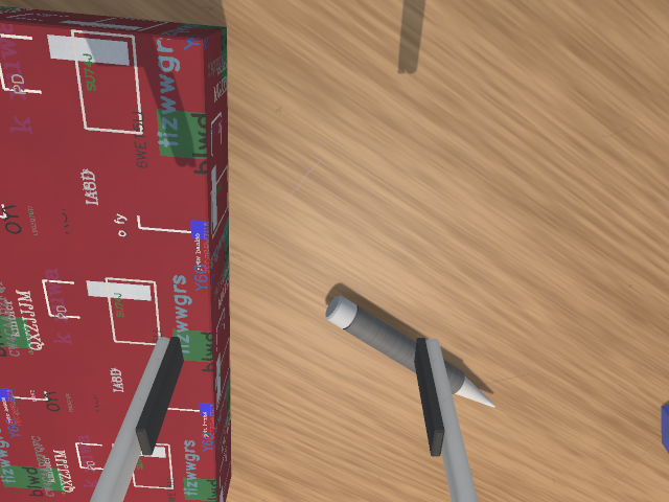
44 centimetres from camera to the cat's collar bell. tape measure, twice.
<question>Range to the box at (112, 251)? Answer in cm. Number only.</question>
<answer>20.7</answer>
